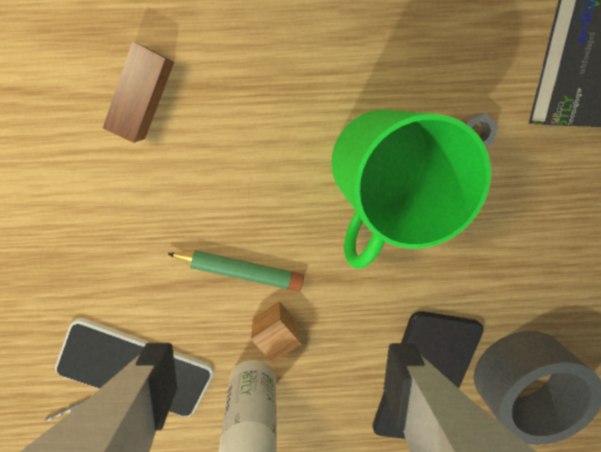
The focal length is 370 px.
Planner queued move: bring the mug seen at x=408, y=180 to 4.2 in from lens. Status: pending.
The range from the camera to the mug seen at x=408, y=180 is 12.6 in.
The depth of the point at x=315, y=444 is 16.5 in.
